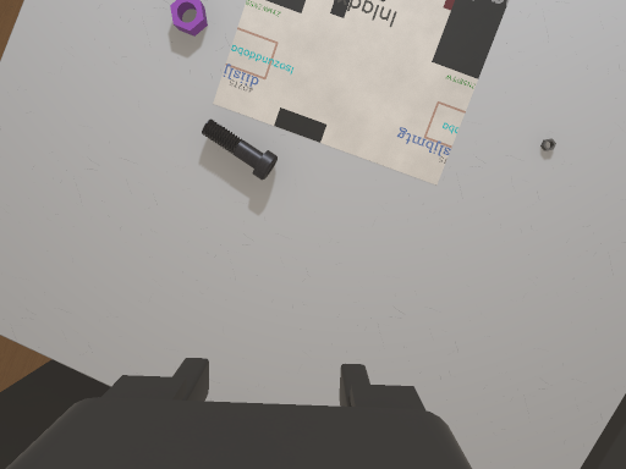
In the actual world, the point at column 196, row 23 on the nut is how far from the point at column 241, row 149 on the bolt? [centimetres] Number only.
11

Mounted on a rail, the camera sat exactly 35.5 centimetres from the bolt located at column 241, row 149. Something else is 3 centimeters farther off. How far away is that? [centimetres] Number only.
38.5

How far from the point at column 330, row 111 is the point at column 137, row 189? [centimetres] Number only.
18.6

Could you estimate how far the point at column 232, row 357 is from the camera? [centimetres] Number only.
39.6

